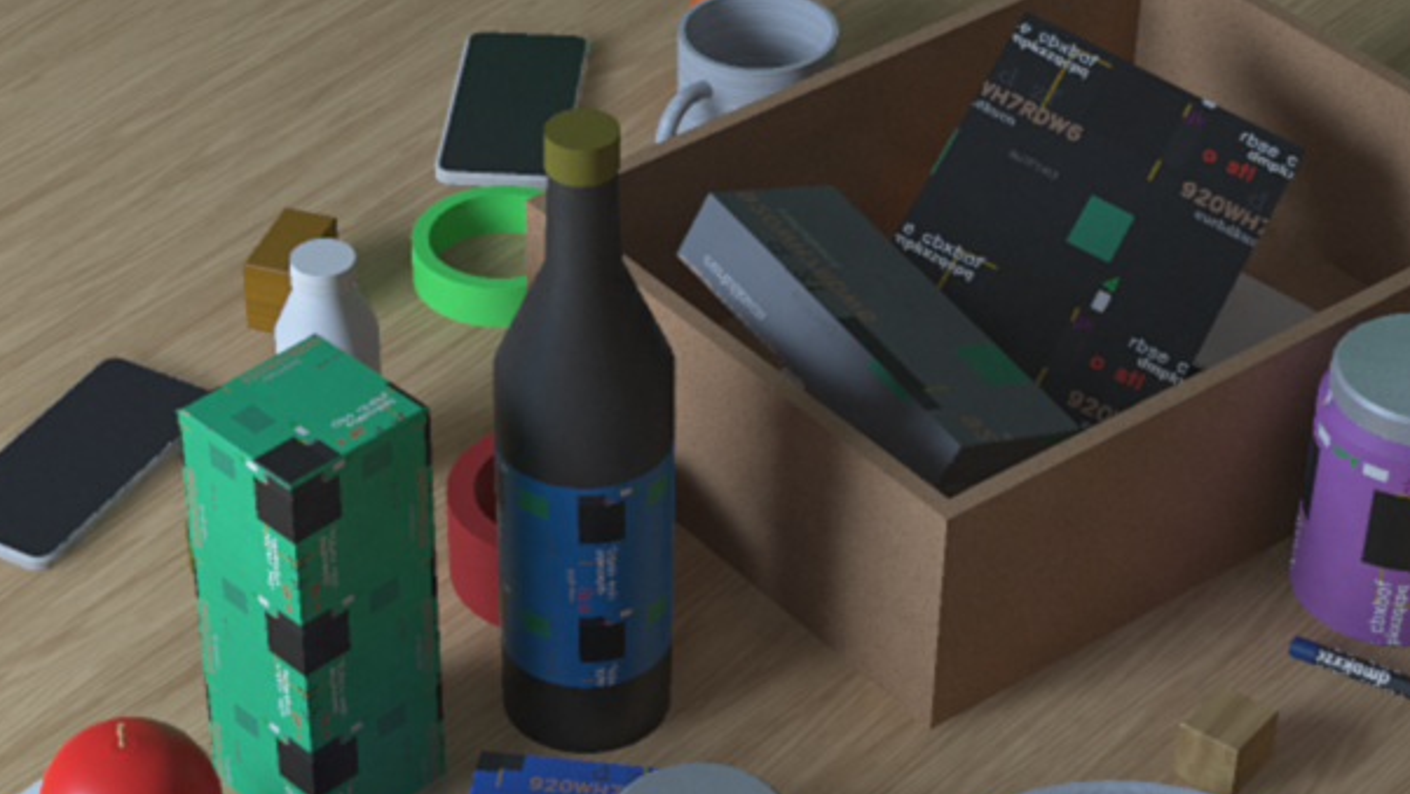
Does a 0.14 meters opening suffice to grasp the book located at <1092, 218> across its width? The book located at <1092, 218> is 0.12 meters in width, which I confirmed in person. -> Yes.
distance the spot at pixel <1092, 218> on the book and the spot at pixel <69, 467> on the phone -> 0.4 meters.
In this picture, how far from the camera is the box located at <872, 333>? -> 1.26 meters.
